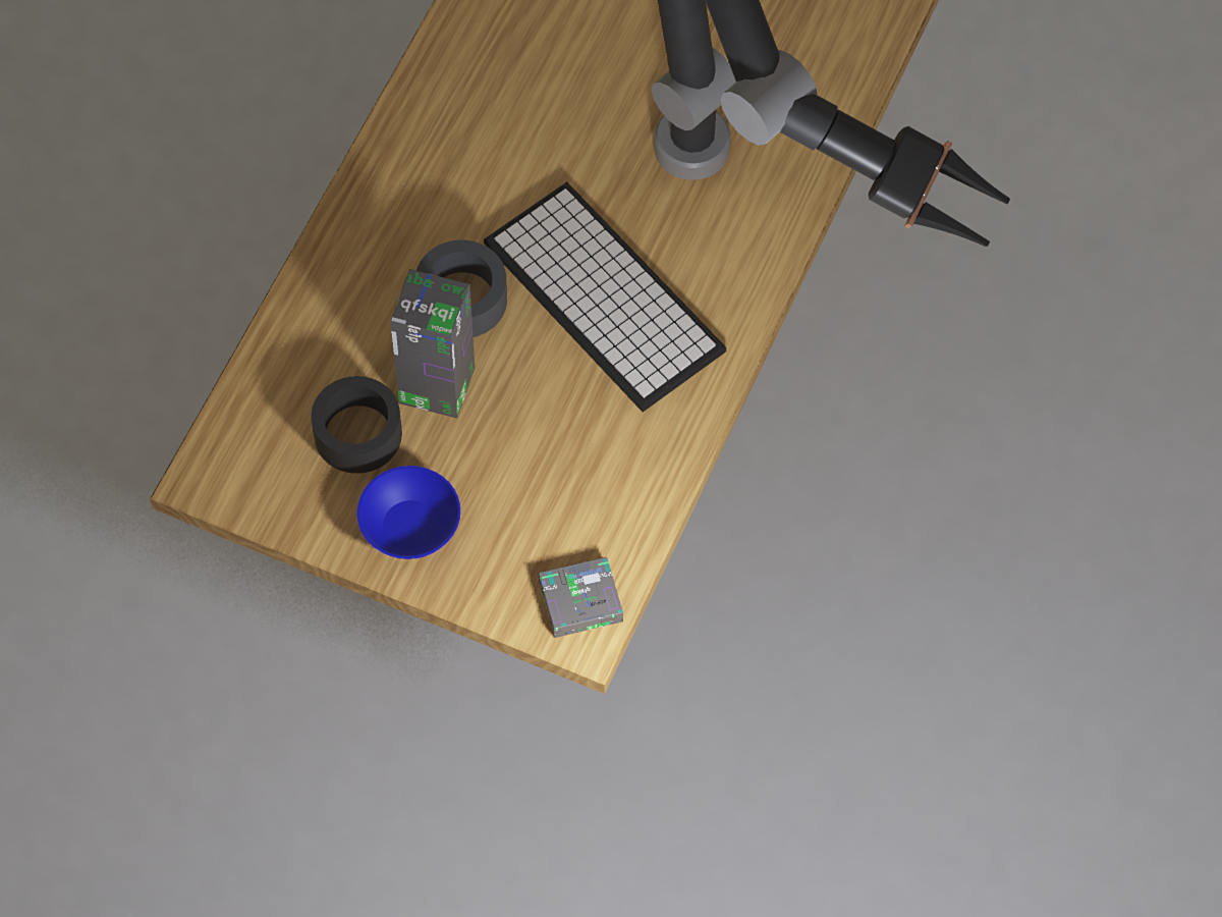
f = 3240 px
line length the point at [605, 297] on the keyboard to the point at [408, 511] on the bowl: 0.36 meters.
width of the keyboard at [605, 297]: 0.13 meters.
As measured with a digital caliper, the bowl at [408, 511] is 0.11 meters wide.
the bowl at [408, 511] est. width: 0.11 meters.
